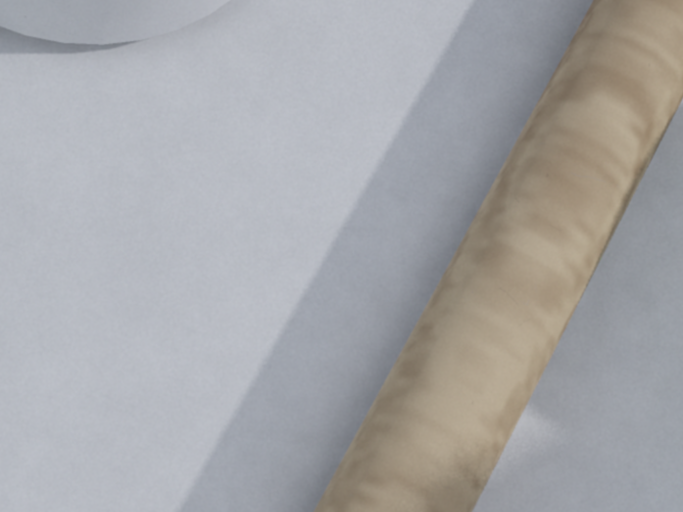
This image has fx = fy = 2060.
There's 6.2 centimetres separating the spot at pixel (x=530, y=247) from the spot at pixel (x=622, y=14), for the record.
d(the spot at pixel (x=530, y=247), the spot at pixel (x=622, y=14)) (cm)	6.2
